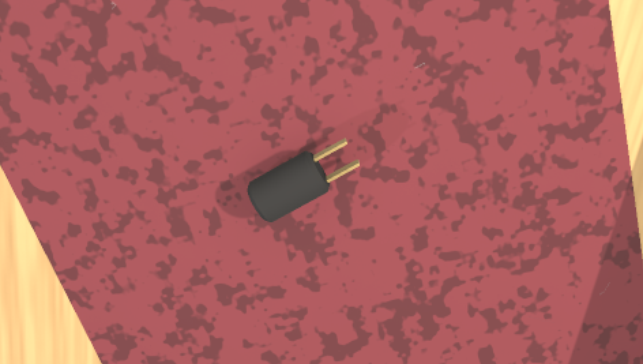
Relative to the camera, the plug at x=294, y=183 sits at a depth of 32.1cm.
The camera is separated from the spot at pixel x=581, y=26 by 32cm.
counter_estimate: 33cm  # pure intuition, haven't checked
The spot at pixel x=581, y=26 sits 32cm from the camera.
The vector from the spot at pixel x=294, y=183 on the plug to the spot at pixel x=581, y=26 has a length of 15.6cm.
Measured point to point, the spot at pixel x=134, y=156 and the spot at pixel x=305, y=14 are 11.1cm apart.
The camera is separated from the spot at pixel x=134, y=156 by 33.7cm.
